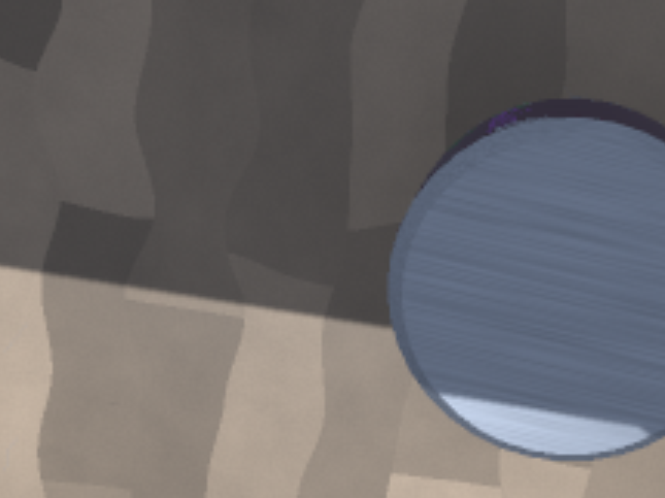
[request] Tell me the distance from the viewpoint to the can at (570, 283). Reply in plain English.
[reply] Measured from the camera, the can at (570, 283) is 22.8 centimeters away.
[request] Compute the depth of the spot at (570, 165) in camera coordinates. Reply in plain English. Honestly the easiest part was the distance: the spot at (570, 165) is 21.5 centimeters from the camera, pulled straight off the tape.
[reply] Relative to the camera, the spot at (570, 165) sits at a depth of 21.5 centimeters.
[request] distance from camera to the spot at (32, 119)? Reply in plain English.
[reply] The range from the camera to the spot at (32, 119) is 27.7 centimeters.
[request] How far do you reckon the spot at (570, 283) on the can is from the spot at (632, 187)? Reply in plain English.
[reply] Going straight from the spot at (570, 283) on the can to the spot at (632, 187) covers 2.6 centimeters.
